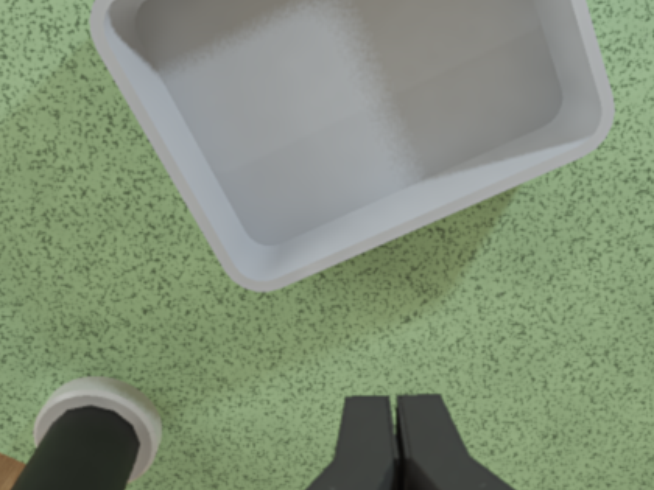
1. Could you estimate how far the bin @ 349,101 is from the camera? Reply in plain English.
The bin @ 349,101 sits about 392 mm away.
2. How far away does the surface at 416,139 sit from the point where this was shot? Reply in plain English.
Maybe 401 mm.
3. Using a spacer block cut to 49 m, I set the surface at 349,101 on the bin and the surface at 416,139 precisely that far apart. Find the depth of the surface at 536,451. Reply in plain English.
The depth is 495 mm.
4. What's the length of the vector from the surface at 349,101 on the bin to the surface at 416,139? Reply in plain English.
49 m can't be right. It looks like about 49 mm.
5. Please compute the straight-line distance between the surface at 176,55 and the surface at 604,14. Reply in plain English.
Around 261 mm, point to point.
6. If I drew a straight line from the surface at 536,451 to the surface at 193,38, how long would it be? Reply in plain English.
About 400 mm apart.
